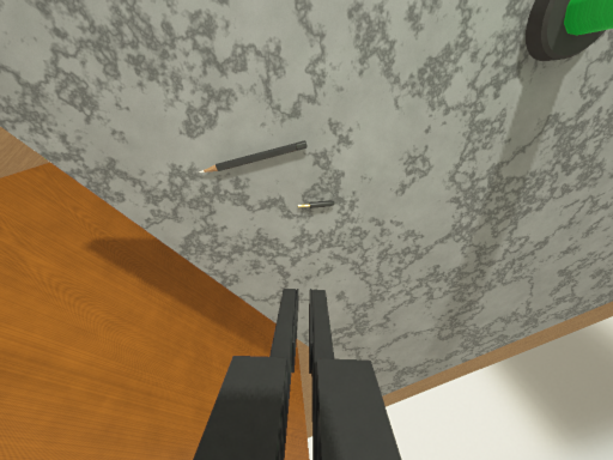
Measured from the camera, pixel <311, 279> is 15.8in away.
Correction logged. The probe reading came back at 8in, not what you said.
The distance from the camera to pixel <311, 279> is 8in.
